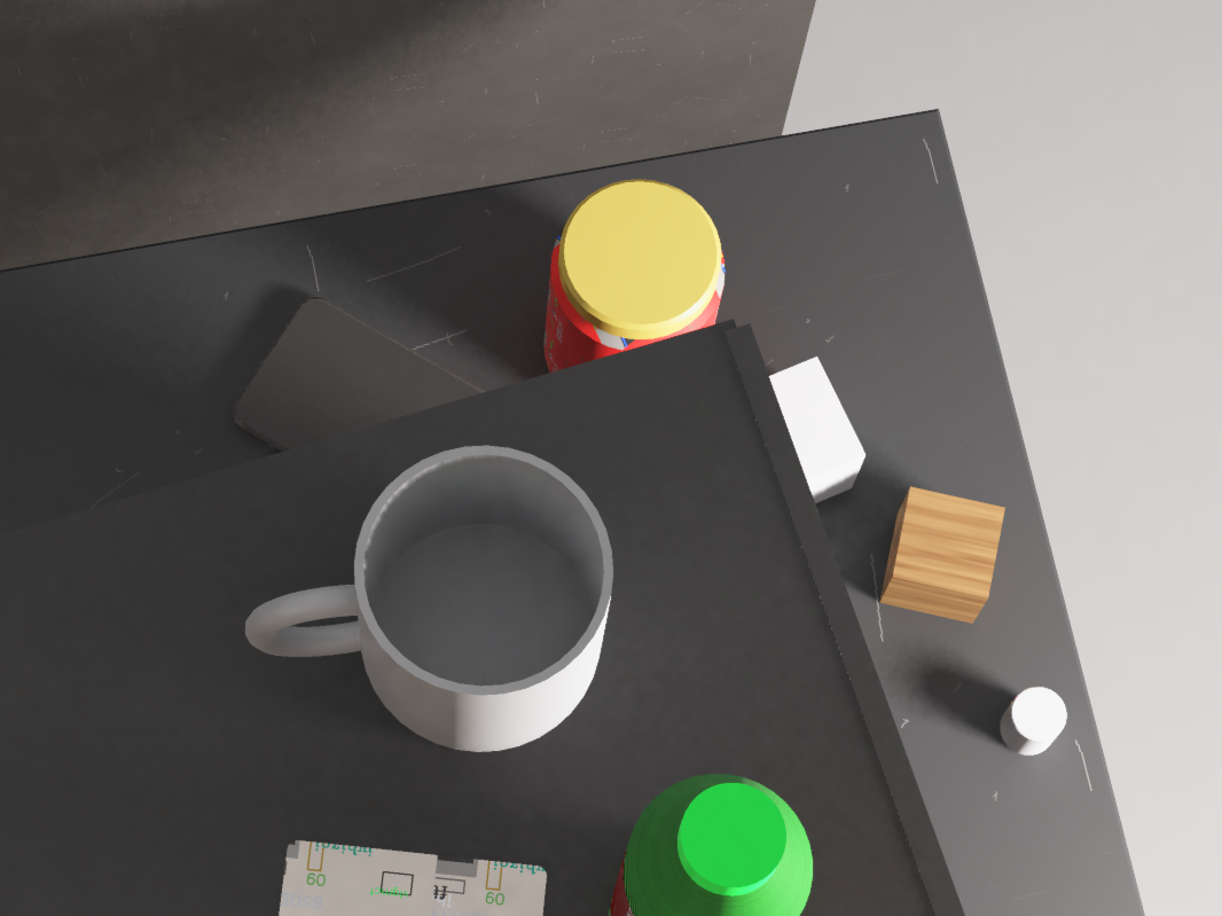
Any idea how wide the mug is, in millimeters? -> 86mm
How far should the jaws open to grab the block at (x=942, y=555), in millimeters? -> 45mm
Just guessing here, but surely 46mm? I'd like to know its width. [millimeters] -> 45mm
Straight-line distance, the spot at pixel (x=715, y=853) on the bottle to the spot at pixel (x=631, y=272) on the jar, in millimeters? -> 479mm
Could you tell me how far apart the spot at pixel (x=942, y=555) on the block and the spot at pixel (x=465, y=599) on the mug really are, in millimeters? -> 370mm
